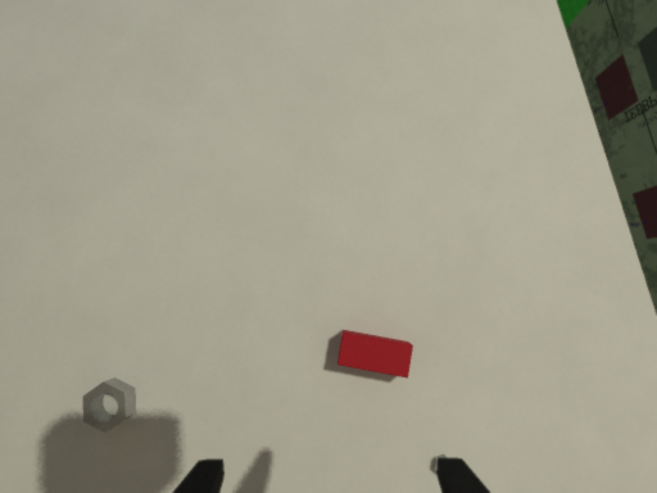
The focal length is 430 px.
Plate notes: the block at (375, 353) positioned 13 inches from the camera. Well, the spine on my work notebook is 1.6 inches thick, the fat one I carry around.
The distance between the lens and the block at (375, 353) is 13 inches.
